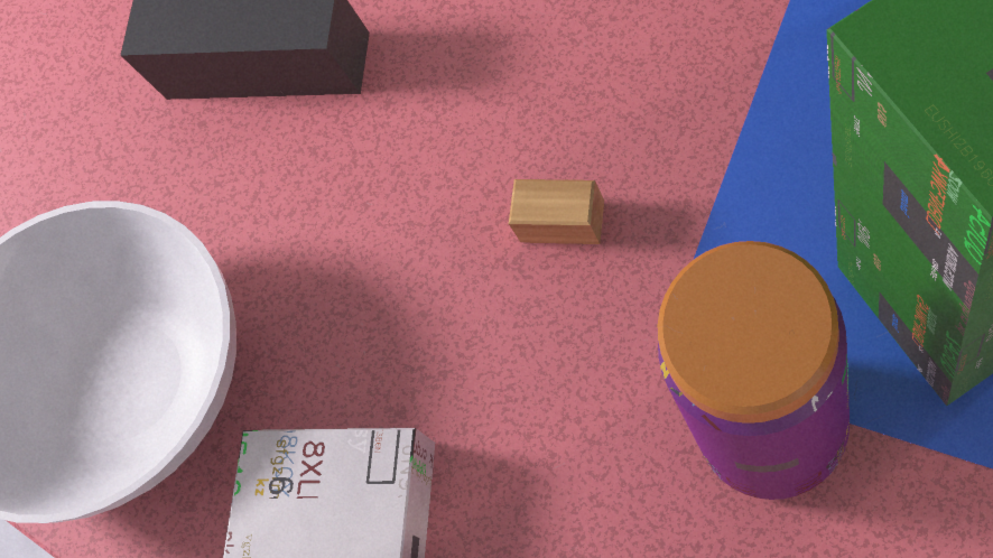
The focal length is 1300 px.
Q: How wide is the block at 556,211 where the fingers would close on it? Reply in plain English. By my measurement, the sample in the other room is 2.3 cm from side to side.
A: Looks like 2.7 cm.
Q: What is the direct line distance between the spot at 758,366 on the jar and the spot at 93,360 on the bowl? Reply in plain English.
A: Somewhere around 33.4 cm.
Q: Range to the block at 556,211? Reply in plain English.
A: Roughly 55.3 cm.
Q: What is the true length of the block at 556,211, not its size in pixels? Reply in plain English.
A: Somewhere around 3.9 cm.
